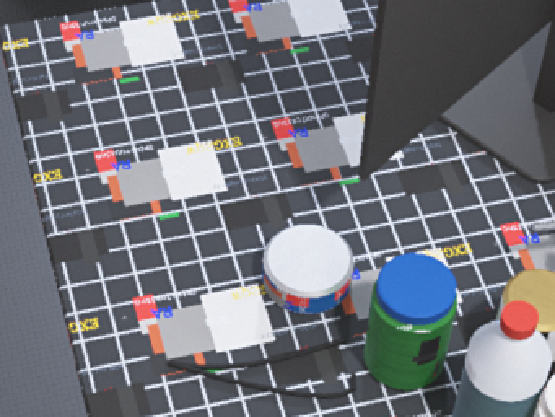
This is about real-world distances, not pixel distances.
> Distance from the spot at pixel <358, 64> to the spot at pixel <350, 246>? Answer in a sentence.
It's about 0.24 m.
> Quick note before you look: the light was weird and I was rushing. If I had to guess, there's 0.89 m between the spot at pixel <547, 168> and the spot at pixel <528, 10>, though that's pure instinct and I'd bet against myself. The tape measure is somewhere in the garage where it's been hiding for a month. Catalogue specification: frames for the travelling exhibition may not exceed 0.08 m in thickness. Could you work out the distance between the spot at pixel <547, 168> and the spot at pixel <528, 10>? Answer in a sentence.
That's roughly 0.18 m.
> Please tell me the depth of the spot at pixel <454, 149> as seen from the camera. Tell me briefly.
Somewhere near 1.66 m.
